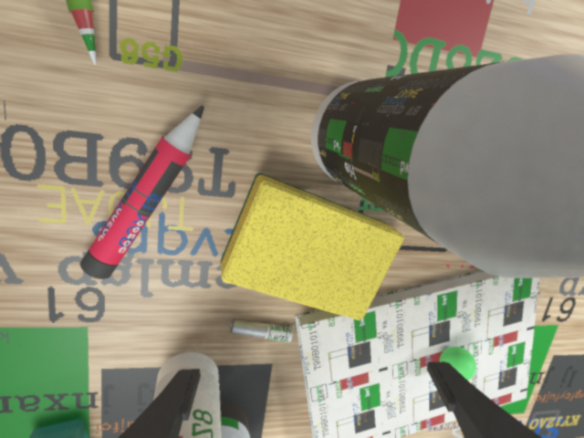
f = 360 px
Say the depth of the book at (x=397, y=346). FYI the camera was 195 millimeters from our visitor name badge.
280 millimeters.
